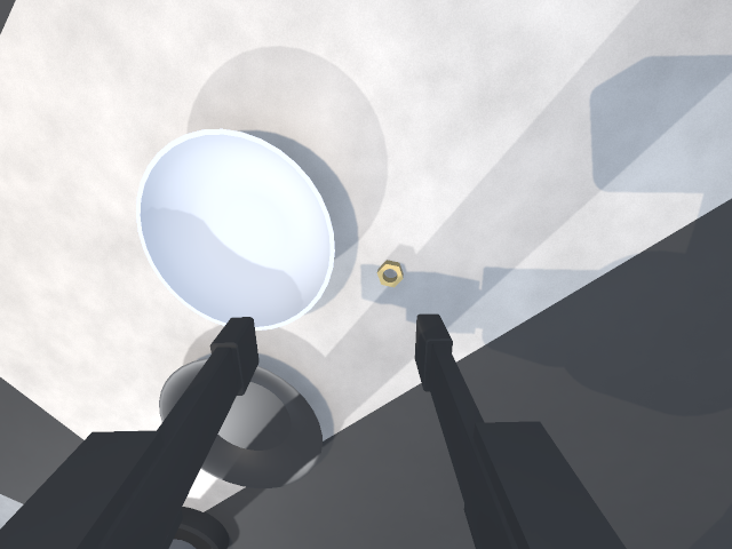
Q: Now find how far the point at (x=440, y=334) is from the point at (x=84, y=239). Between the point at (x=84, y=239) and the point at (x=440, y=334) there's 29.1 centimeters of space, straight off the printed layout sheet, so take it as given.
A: 29.1 centimeters.
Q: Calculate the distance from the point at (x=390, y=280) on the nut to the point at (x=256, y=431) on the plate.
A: 20.1 centimeters.
